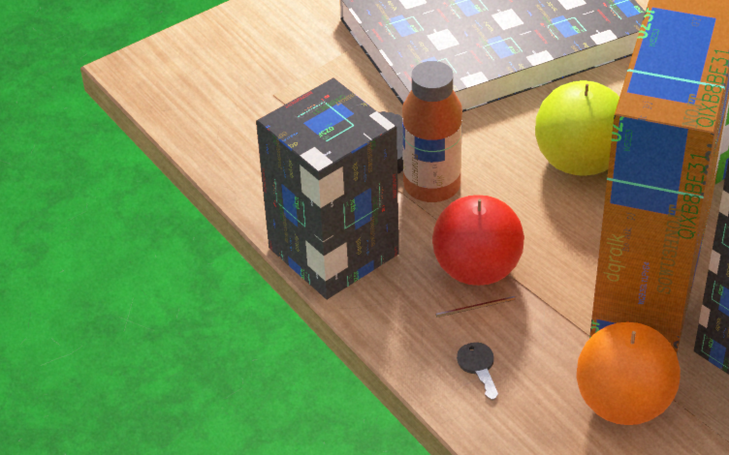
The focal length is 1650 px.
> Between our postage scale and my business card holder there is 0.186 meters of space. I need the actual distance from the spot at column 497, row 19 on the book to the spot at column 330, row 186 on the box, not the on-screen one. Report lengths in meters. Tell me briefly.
Estimated: 0.316 meters.
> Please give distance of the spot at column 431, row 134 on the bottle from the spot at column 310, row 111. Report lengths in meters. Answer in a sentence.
My estimate is 0.108 meters.
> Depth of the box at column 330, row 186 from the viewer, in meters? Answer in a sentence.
It's roughly 1.106 meters from the lens.
